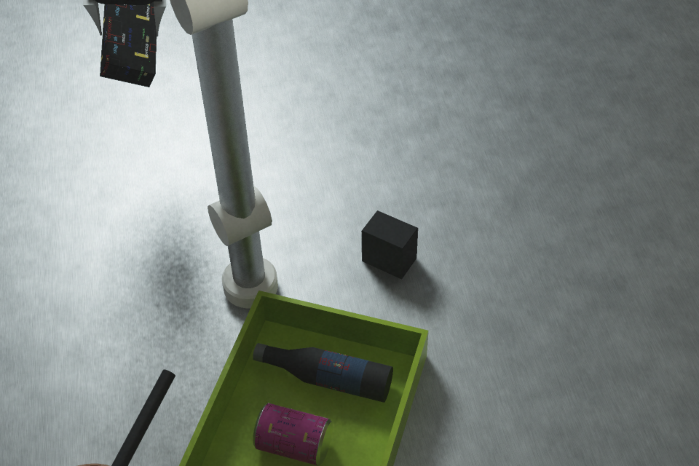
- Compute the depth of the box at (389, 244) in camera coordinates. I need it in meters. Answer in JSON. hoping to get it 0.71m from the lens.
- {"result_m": 1.78}
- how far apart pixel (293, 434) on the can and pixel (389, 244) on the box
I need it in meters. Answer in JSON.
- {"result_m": 0.4}
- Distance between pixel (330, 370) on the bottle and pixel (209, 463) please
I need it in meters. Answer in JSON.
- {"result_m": 0.24}
